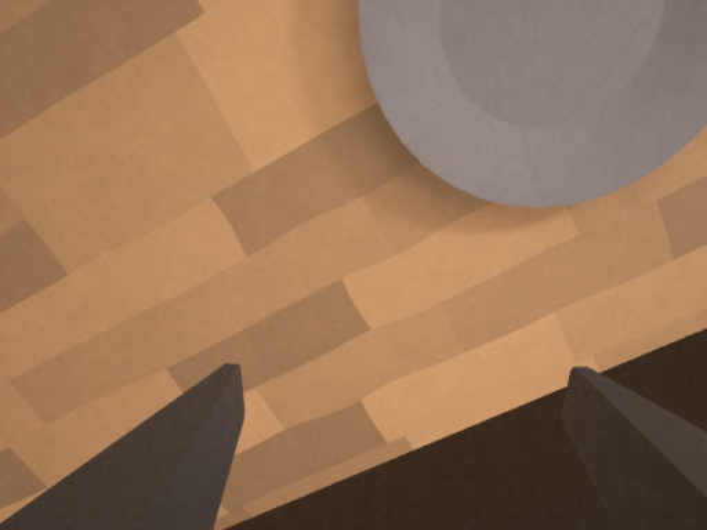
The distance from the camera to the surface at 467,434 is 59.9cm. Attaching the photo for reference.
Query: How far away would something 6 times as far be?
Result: 359.4cm
